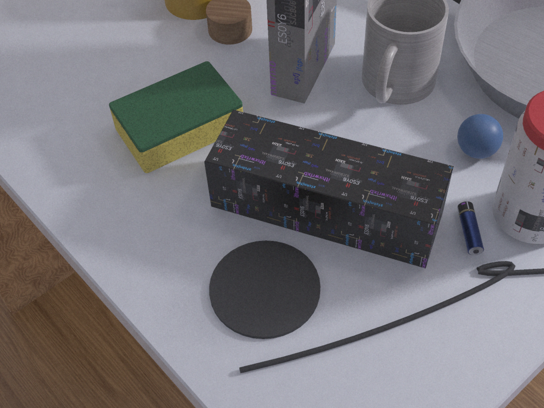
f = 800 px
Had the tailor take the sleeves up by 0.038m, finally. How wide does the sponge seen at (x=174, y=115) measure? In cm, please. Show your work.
Depth ~ 79.0 cm
Edges: (162, 80), (195, 150)
Apparent size = sqrt((195 - 162)**2 + (150 - 80)**2) = 77 px
Real size = depth * apparent size / focal length = 79.0 * 77 / 800 = 7.6 cm
